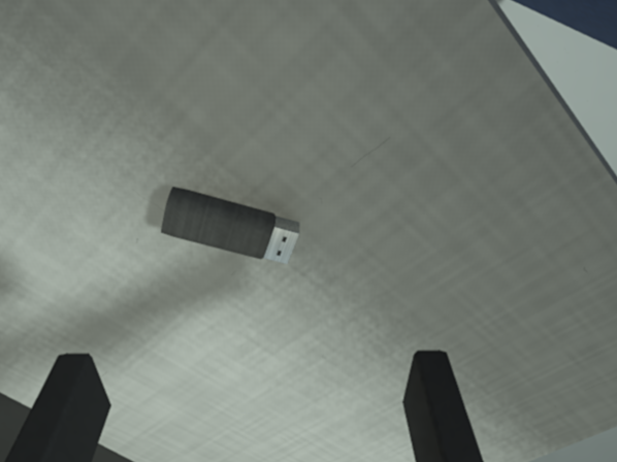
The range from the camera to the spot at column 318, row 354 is 237 mm.
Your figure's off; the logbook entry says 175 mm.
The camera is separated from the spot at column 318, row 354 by 175 mm.
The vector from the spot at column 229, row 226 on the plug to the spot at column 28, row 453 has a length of 72 mm.
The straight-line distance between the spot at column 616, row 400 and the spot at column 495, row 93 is 151 mm.
